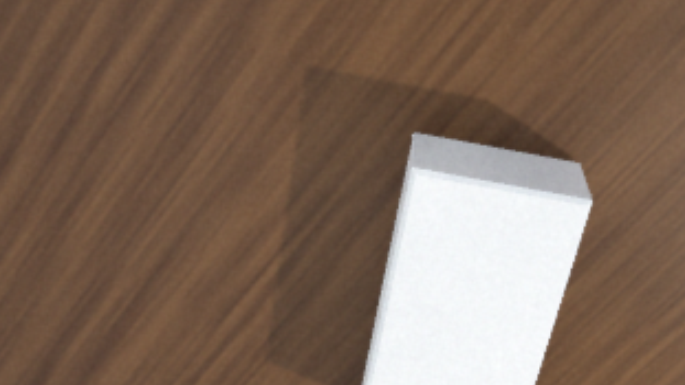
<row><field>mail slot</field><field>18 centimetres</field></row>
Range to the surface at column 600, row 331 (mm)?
257 mm
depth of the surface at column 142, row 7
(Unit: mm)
227 mm
